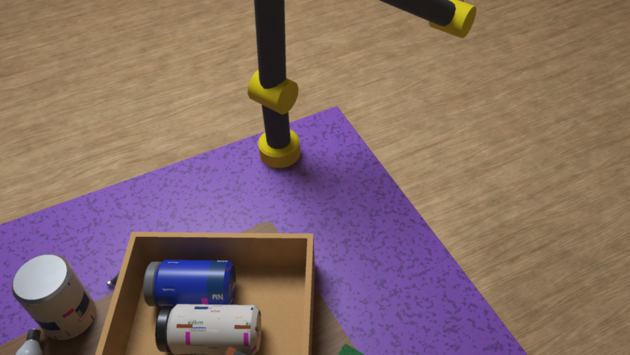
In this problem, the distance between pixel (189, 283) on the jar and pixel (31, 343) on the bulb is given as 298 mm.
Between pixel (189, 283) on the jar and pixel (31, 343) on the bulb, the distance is 298 mm.
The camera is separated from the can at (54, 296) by 953 mm.
